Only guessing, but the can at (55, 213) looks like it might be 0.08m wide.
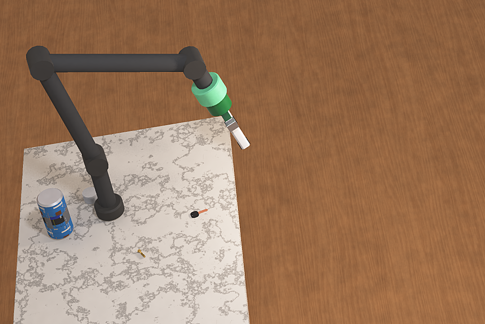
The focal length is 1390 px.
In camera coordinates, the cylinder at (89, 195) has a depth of 3.52m.
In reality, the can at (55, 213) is 0.06m wide.
